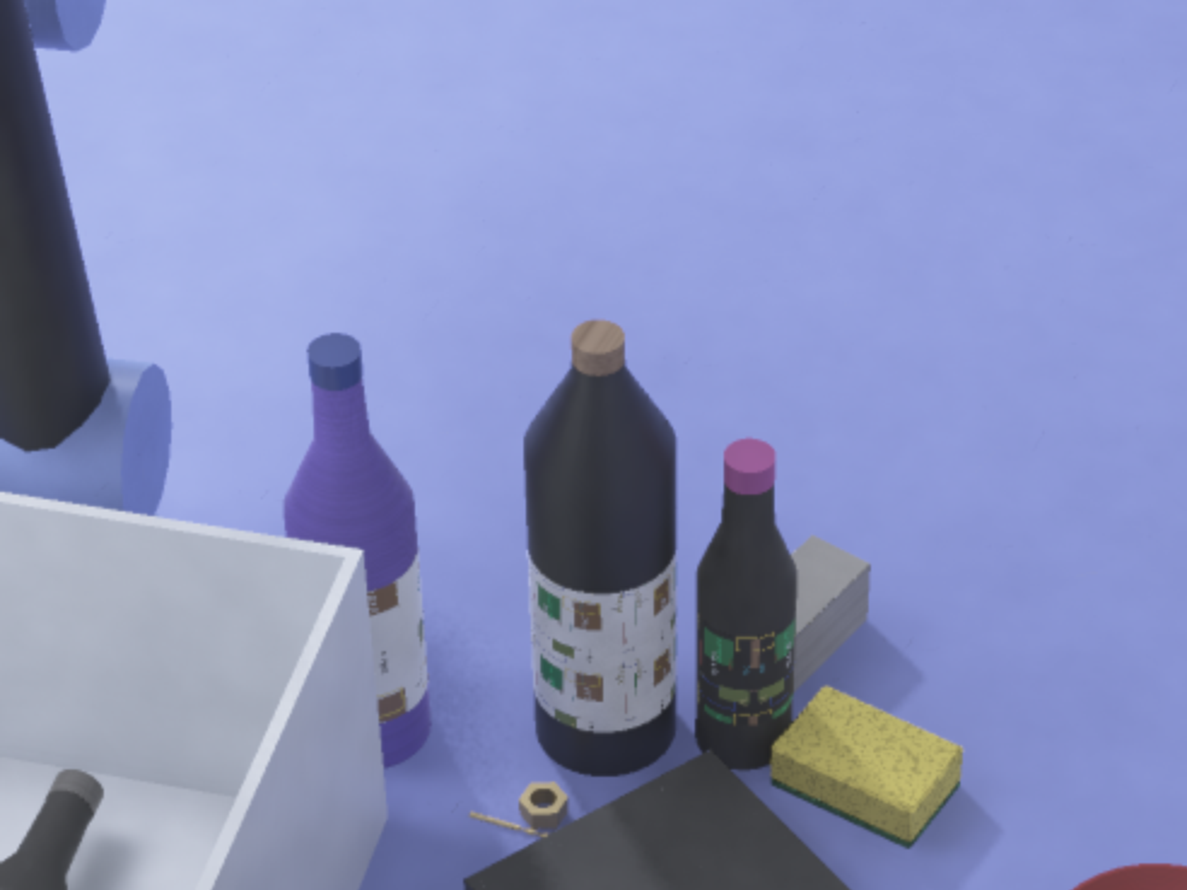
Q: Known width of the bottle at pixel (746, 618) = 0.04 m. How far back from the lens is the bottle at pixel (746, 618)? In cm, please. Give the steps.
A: True span ≈ 4.0 cm (from the question)
Opposite edges: (698, 602), (795, 605)
Apparent span = √((795 − 698)² + (605 − 602)²) = 97 px
Focal length ≈ 3140 px
Distance = focal length × true span ÷ apparent span = 3140 × 4.0 ÷ 97 = 129.5 cm
